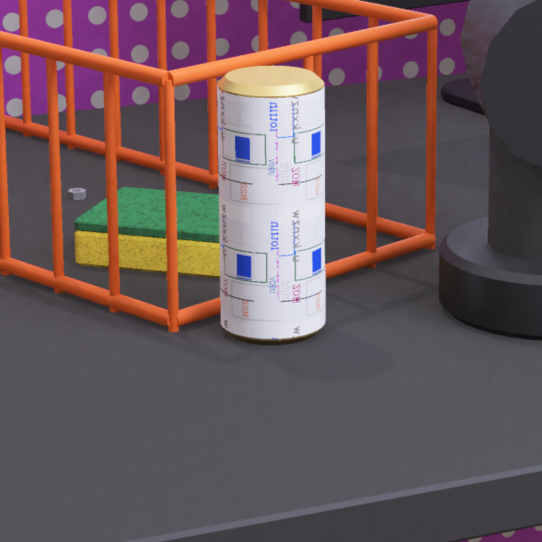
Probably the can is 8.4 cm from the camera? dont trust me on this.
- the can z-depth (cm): 115.9
